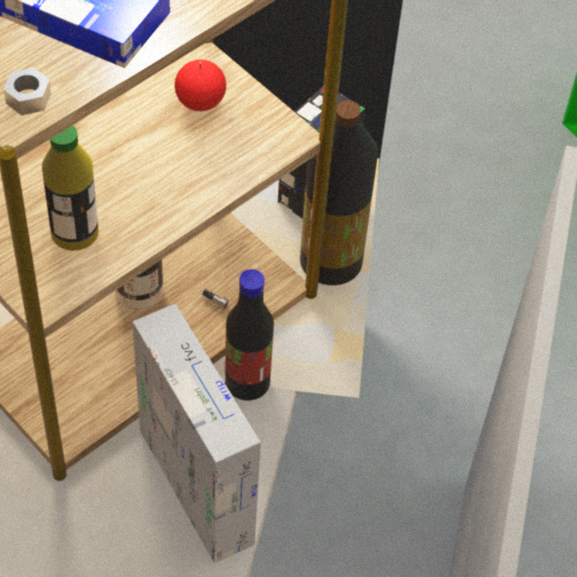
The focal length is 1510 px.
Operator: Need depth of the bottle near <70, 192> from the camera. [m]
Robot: 1.63 m
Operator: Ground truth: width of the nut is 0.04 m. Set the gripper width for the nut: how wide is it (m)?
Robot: 0.04 m
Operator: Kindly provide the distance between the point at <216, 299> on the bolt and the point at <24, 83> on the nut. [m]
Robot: 0.61 m
